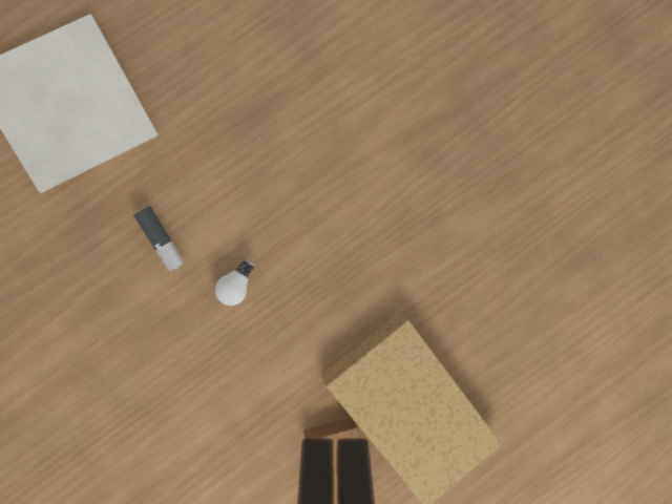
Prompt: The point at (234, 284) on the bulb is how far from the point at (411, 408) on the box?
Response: 6.9 in

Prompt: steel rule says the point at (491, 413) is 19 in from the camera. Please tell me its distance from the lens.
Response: 19 in

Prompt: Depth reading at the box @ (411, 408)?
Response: 17.2 in

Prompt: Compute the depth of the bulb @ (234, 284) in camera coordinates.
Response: 16 in

